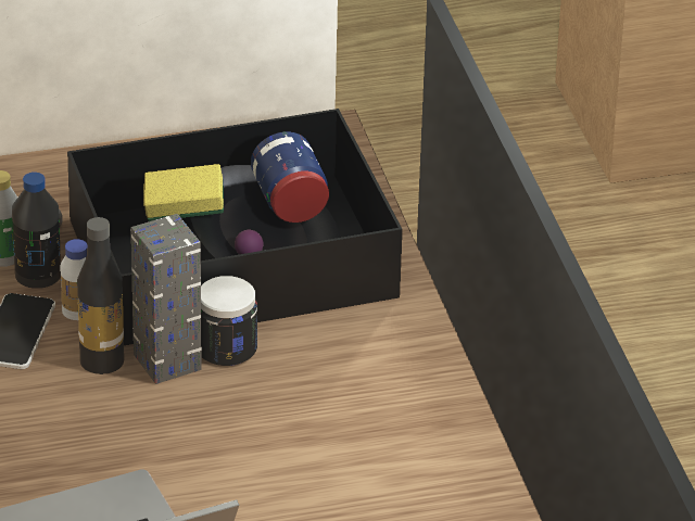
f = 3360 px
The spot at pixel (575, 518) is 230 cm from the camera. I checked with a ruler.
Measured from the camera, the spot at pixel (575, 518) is 230 cm away.
